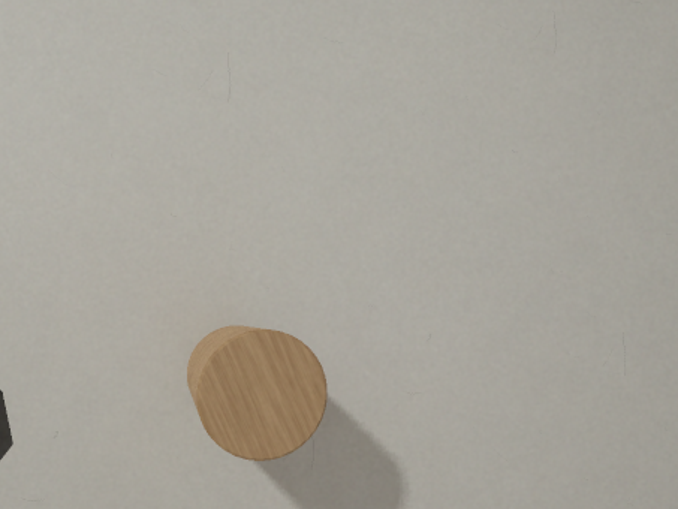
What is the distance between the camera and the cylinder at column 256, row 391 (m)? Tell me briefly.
0.21 m from the camera.
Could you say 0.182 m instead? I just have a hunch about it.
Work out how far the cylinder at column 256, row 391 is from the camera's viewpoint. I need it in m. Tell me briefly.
Somewhere near 0.21 m.
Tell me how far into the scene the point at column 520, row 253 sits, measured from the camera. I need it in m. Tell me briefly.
Around 0.329 m.
